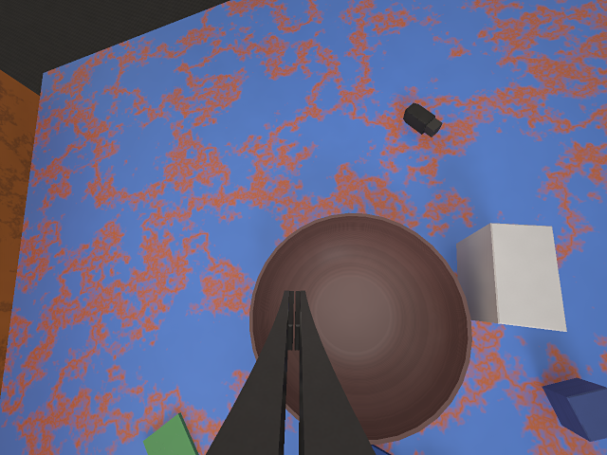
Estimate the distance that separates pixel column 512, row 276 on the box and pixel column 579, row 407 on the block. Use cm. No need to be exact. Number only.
12

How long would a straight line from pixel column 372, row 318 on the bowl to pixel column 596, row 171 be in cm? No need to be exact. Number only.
28

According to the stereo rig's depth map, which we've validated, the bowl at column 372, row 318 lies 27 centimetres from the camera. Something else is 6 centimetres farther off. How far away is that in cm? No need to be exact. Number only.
33

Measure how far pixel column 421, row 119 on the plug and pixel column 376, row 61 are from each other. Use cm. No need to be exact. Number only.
13

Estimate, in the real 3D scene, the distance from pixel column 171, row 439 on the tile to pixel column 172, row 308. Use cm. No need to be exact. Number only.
13

